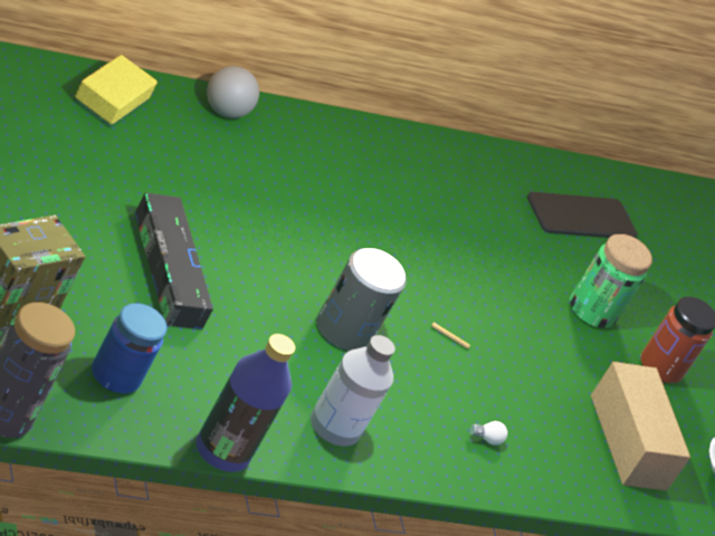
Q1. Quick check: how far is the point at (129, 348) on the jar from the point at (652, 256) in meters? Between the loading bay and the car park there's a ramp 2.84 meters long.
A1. 0.94

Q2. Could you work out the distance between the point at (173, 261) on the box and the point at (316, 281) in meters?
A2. 0.22

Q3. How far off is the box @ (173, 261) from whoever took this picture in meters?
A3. 3.68

